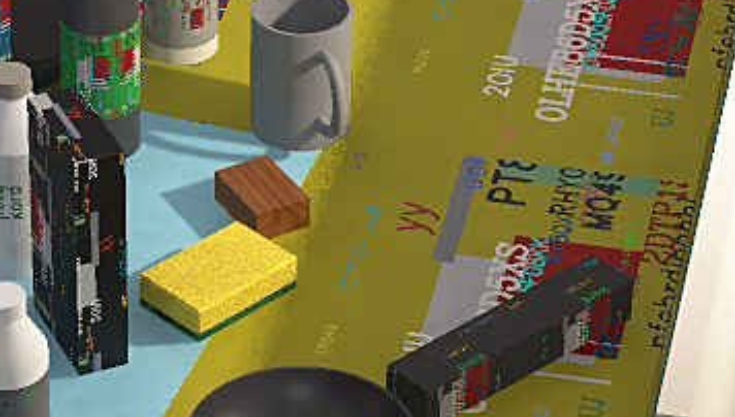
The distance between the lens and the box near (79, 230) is 272cm.
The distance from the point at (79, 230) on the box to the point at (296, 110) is 33cm.
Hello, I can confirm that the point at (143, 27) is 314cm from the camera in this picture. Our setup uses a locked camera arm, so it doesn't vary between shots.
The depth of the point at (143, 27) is 314cm.
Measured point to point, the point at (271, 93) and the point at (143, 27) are 17cm apart.
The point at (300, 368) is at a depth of 275cm.
